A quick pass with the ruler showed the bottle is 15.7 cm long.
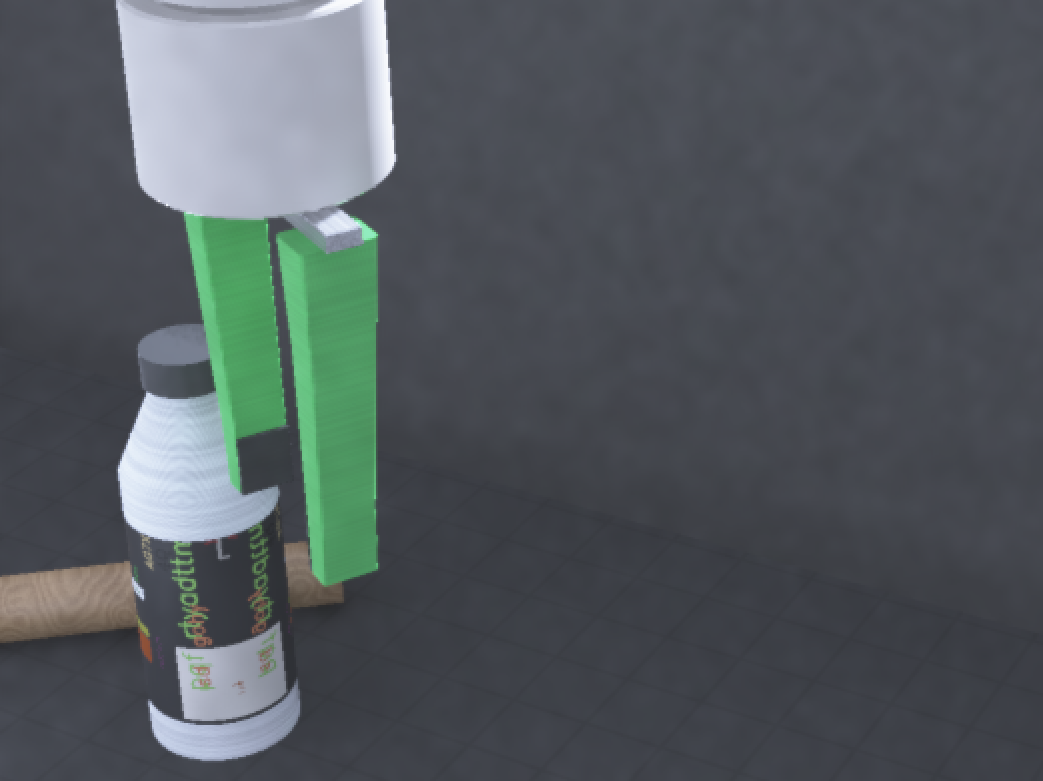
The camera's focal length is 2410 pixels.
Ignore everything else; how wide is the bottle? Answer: 5.2 cm
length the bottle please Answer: 15.7 cm
